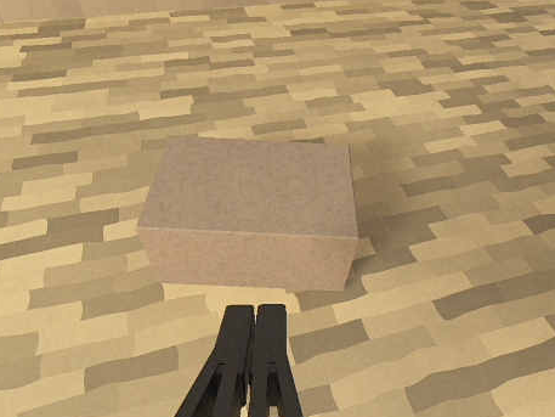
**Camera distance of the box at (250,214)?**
19.6 centimetres

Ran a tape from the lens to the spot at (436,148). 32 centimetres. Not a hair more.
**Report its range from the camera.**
32 centimetres

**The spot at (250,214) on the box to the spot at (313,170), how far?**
4.8 centimetres

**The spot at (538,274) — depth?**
23.9 centimetres

